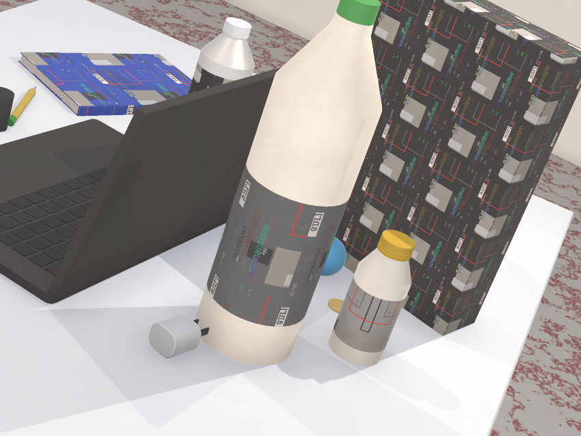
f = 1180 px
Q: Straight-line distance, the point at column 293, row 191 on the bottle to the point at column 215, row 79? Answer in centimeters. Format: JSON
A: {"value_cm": 43.3}
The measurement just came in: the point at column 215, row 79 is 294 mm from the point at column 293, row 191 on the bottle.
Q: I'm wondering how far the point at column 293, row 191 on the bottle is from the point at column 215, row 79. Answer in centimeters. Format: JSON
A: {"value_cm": 29.4}
